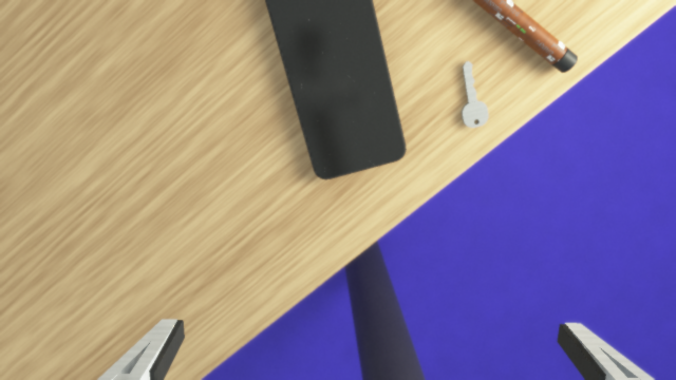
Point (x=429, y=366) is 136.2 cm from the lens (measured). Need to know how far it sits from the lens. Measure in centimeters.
136.2 cm.
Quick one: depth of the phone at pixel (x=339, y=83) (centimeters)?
37.8 cm.
